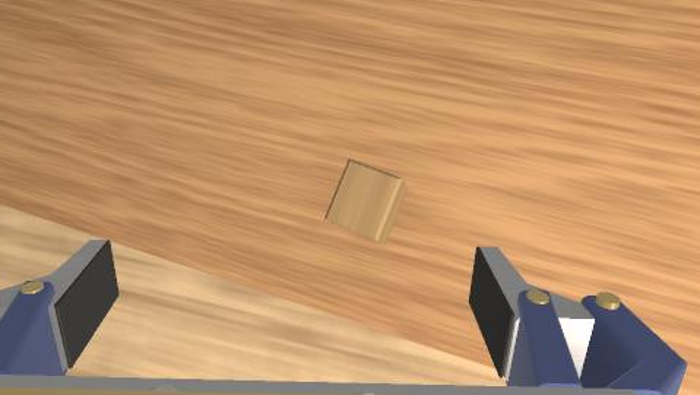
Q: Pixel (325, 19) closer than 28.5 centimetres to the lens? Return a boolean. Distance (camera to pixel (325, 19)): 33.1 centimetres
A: False
